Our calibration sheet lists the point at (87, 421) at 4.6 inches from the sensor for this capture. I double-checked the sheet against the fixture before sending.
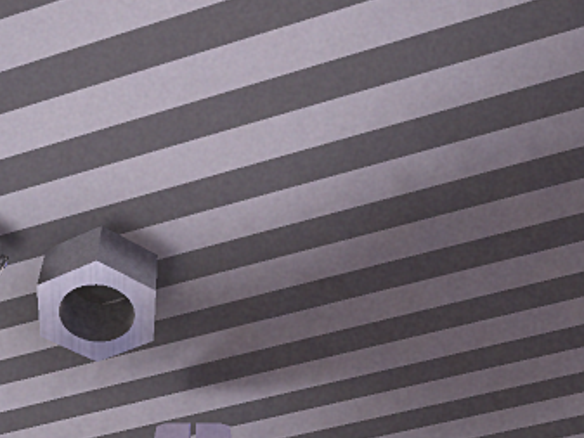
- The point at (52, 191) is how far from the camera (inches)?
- Depth: 3.7 inches.
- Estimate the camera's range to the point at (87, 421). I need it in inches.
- Using the given value, 4.6 inches.
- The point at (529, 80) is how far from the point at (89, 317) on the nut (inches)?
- It comes to 2.5 inches.
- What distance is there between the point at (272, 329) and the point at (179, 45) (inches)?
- I get 1.8 inches.
